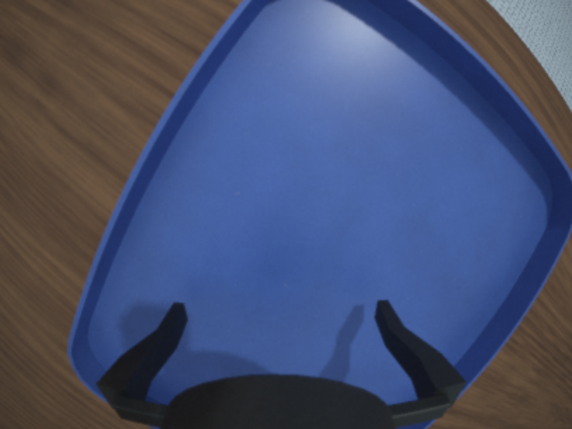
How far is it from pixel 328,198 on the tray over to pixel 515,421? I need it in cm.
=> 37
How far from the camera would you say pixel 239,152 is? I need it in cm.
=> 14.4
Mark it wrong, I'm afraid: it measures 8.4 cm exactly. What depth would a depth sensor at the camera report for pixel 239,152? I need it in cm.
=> 8.4
